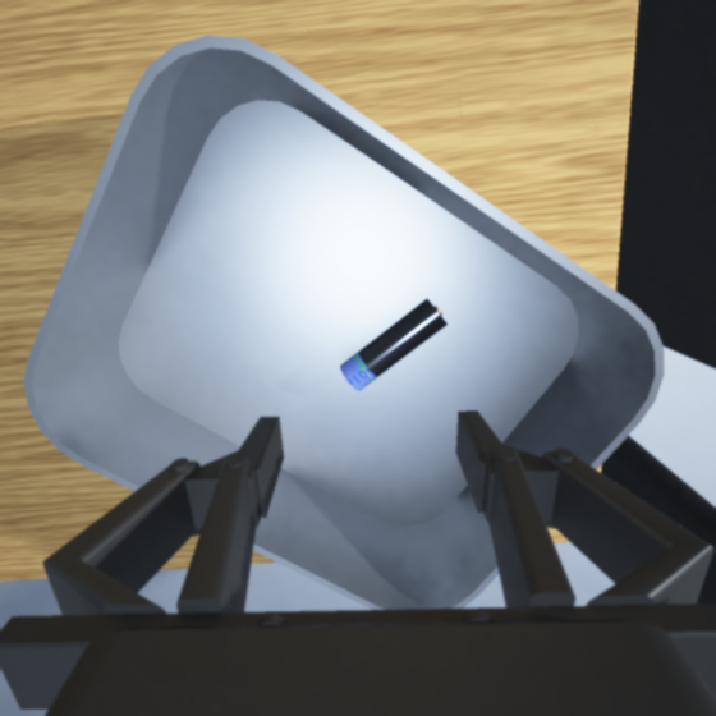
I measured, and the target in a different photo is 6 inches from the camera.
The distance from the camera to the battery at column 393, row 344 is 10 inches.
